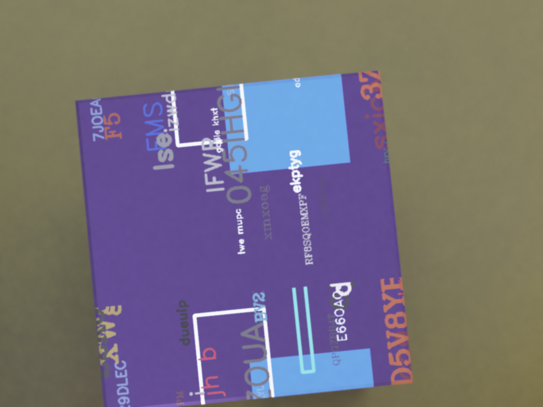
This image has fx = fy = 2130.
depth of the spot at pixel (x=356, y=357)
Approximately 18.7 inches
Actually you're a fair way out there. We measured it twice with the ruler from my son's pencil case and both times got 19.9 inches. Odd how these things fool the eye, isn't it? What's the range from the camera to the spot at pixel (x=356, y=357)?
19.9 inches
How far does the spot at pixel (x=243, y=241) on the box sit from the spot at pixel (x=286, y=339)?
Approximately 1 inch
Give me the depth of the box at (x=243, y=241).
Approximately 20 inches
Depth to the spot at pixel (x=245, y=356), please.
Approximately 19.9 inches
